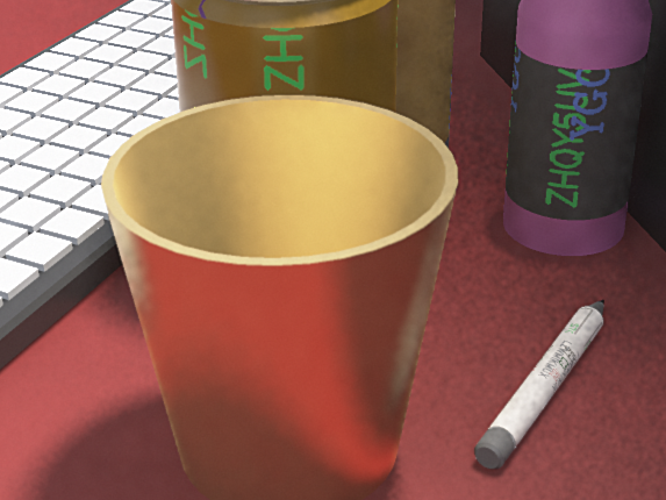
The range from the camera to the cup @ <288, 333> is 30.1 centimeters.
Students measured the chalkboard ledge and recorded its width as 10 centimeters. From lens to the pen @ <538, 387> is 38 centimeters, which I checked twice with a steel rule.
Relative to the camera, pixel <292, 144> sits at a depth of 36.6 centimeters.
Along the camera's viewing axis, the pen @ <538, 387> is 38 centimeters out.
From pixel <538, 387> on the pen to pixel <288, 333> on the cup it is 10.9 centimeters.
